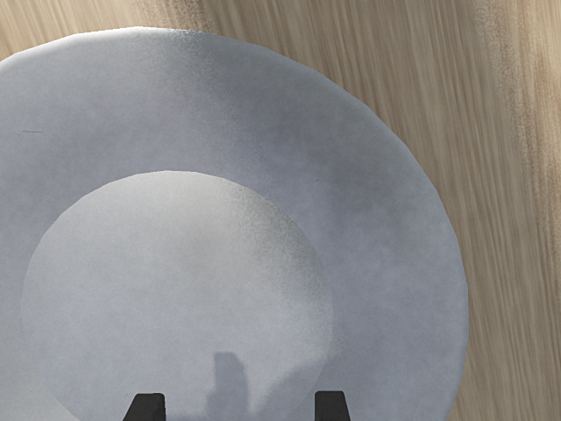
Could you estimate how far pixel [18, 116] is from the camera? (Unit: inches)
5.4 in.
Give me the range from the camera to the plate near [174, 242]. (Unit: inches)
6.4 in.
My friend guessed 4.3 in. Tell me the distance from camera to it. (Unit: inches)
6.4 in.
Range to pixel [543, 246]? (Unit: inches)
6.8 in.
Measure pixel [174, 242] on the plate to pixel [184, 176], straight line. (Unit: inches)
1 in.
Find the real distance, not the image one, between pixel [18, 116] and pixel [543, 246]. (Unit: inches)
7.4 in.
